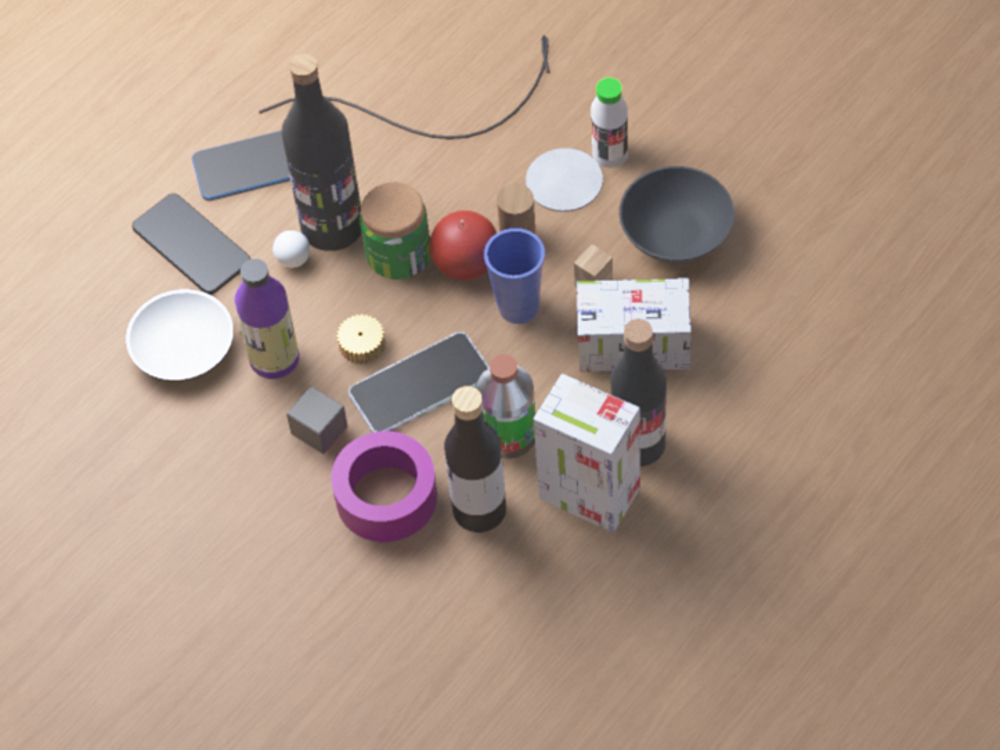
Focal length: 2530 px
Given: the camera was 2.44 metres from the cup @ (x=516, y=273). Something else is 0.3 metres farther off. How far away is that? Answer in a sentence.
That would be 2.74 metres.
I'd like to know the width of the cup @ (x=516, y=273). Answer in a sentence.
In reality, the cup @ (x=516, y=273) is 0.05 metres wide.
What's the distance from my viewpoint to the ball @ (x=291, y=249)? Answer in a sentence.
The depth at the ball @ (x=291, y=249) is 2.46 metres.
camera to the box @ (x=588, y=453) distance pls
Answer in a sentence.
The camera sees the box @ (x=588, y=453) at a depth of 2.22 metres.
